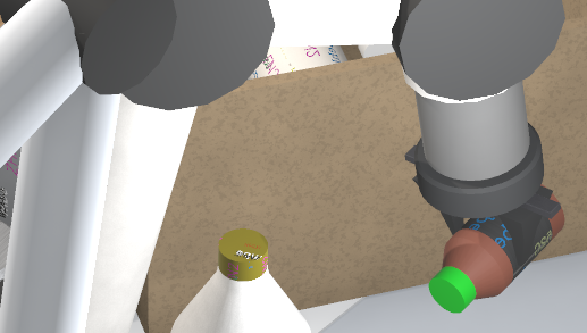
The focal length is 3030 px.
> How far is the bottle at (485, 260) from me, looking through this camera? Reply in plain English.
Around 6.7 feet.
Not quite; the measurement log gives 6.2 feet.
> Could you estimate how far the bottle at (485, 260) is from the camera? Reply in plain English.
The stated value is 6.2 feet.
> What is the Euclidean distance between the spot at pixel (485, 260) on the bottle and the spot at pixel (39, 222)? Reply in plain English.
1.7 feet
